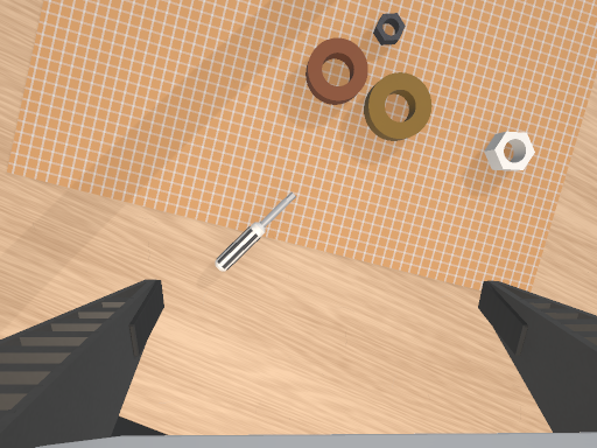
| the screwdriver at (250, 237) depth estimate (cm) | 40.3 |
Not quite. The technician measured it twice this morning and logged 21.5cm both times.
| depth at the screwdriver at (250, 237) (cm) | 21.5 |
